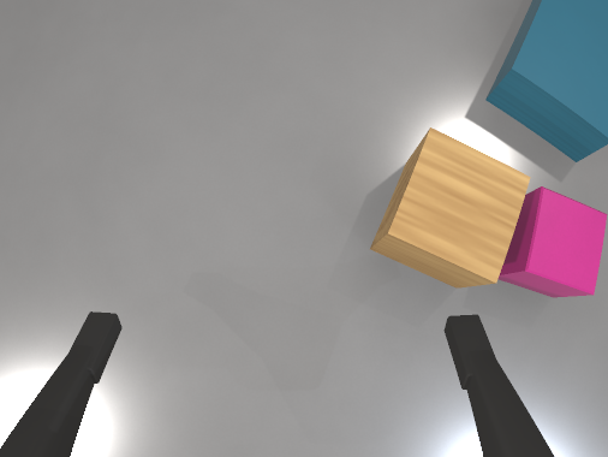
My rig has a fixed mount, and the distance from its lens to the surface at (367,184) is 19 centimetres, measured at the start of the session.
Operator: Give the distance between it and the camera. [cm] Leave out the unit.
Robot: 19
